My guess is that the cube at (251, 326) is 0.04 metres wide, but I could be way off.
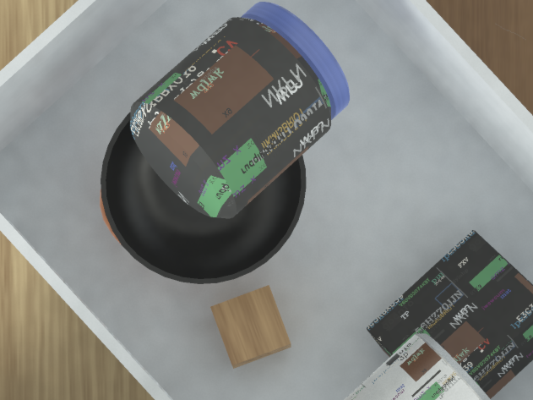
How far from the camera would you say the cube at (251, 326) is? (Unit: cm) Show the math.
Real size ~ 3.7 cm
Endpoints: (221, 337), (280, 316)
Size in the image = sqrt((280 - 221)**2 + (337 - 316)**2) = 63 px
Focal length ~ 2930 px
Distance from the camera = focal length * real size / size in the image = 2930 * 3.7 / 63 = 172.1 cm
